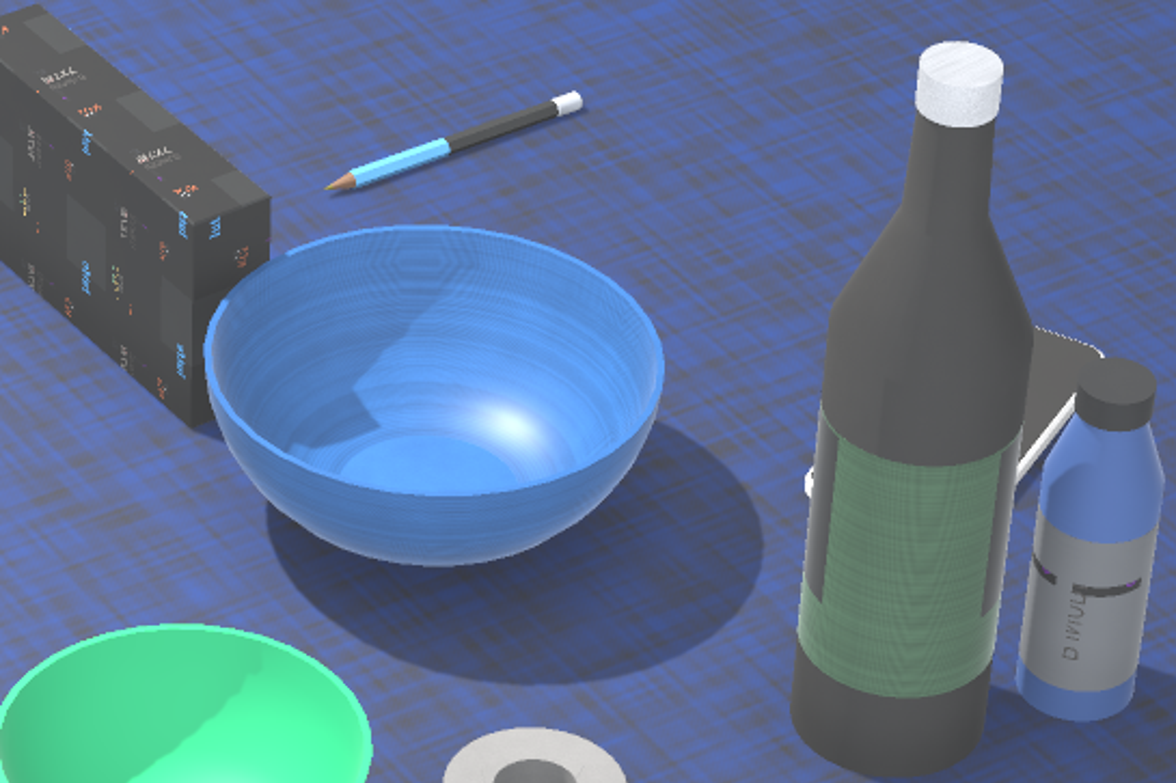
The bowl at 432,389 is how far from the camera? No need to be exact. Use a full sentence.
The z-distance from the camera to the bowl at 432,389 is 2.3 m.
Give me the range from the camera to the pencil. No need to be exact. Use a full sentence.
The pencil has a depth from the camera of 2.4 m.
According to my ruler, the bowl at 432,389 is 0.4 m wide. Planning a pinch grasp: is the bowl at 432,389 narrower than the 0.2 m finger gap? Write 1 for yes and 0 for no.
0
